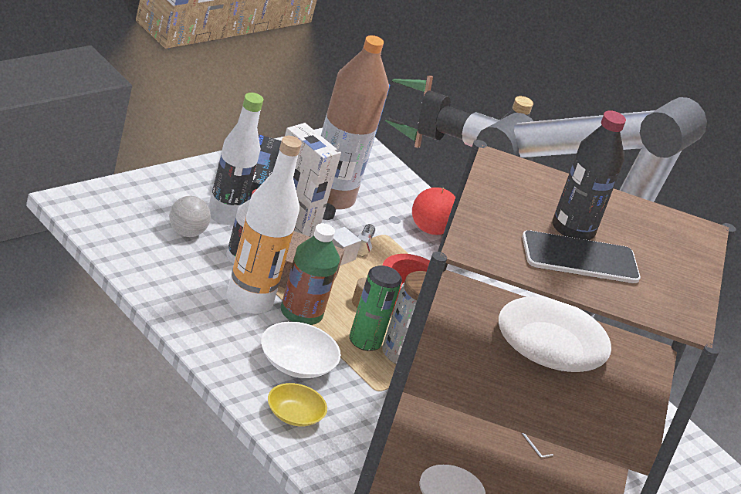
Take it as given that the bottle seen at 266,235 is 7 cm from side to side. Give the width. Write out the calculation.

True size ~ 7.0 cm, as given
Answer: 7.0 cm
